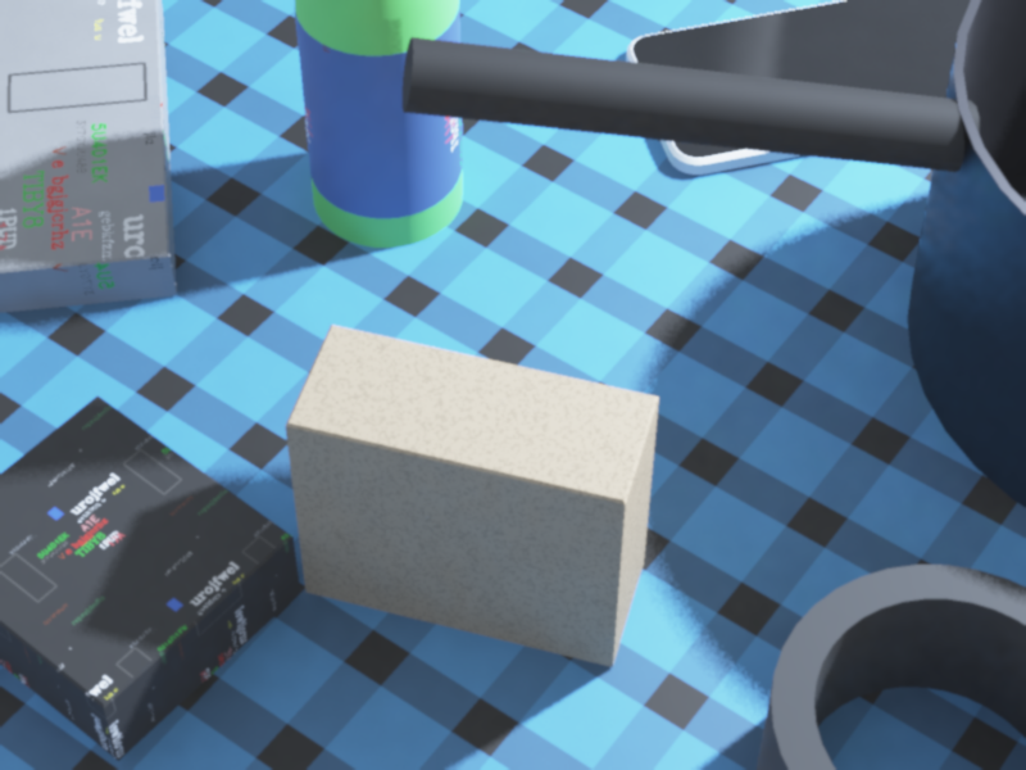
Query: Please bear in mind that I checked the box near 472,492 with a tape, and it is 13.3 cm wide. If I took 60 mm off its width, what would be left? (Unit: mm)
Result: 73
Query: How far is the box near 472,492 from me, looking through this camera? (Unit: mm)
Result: 715
